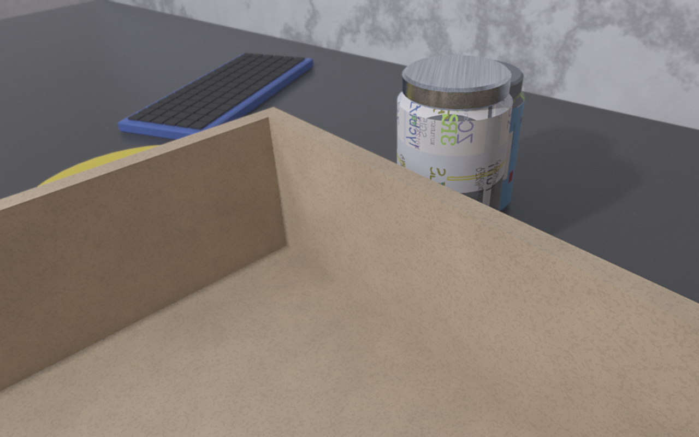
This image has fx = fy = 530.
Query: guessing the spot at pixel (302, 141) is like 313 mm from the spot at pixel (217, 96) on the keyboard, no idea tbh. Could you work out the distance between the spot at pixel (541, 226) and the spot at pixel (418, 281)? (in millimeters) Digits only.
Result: 189
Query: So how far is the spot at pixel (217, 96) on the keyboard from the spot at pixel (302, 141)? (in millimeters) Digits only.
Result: 402
